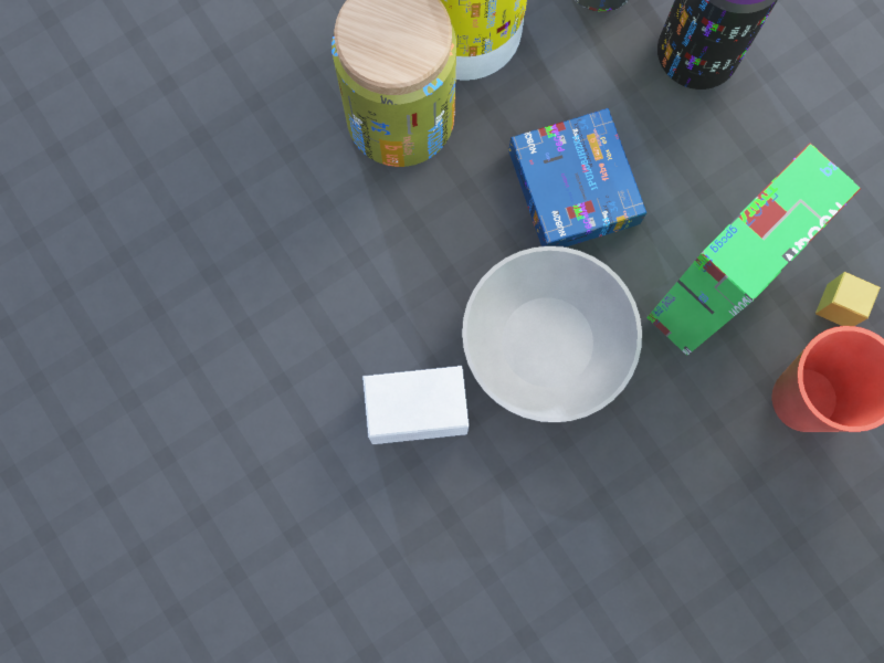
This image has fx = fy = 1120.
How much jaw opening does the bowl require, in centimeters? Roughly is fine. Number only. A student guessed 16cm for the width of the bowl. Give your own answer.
12
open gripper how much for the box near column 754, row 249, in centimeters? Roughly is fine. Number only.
4
